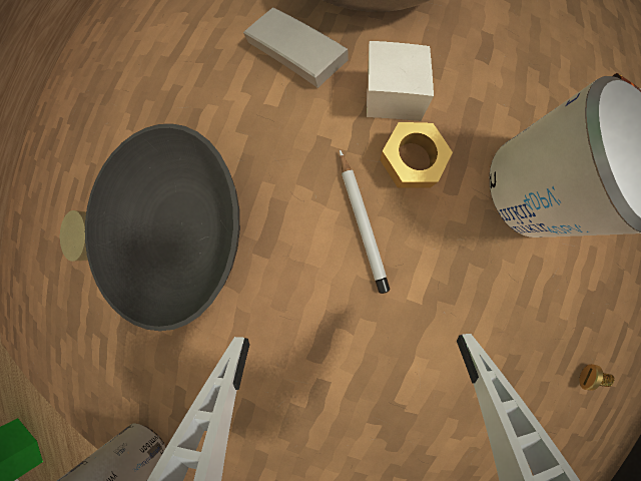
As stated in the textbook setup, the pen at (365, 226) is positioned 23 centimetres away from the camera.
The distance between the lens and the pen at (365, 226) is 23 centimetres.
